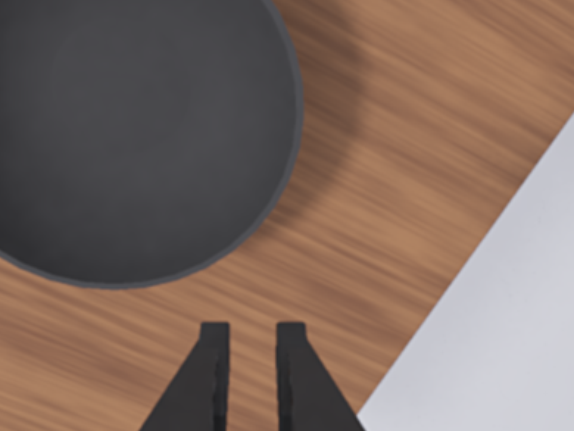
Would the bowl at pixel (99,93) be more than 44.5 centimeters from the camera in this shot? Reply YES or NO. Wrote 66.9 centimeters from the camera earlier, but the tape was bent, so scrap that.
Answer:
NO
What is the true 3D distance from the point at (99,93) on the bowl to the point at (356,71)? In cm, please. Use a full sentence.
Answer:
The 3D distance between the point at (99,93) on the bowl and the point at (356,71) comes to 11.6 centimeters.
